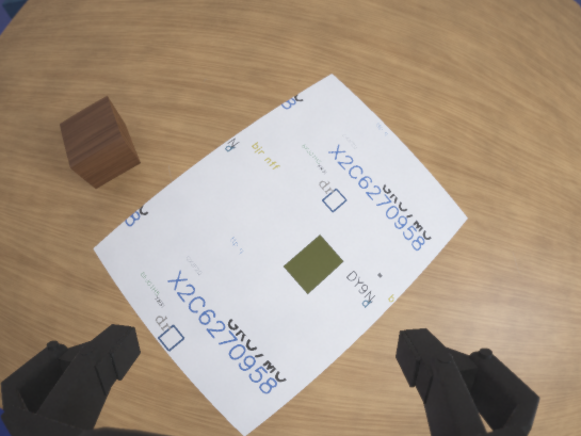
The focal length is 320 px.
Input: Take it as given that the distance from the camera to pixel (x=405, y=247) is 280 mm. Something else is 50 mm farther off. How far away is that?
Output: 330 mm
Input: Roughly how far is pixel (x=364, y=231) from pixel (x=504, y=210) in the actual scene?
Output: 176 mm
